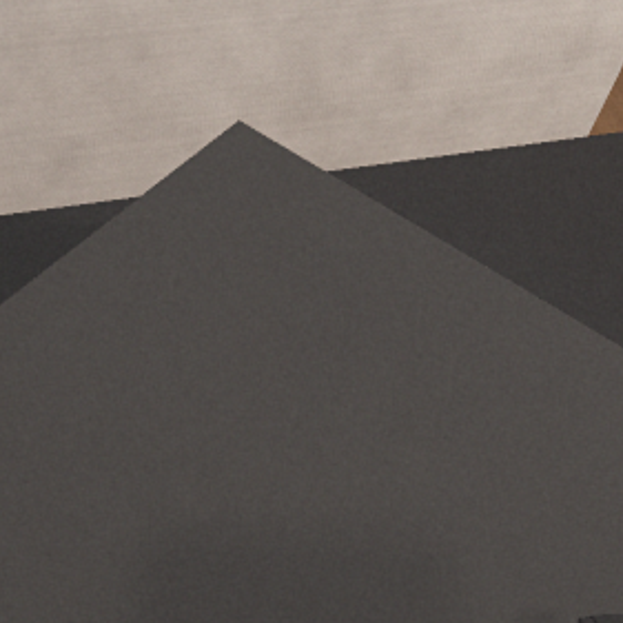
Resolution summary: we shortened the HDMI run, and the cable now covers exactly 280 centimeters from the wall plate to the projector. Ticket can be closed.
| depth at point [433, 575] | 16.1 centimeters |
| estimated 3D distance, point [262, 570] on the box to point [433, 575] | 3 centimeters |
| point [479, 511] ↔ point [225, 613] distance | 5.1 centimeters |
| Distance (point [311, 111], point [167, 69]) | 13.4 centimeters |
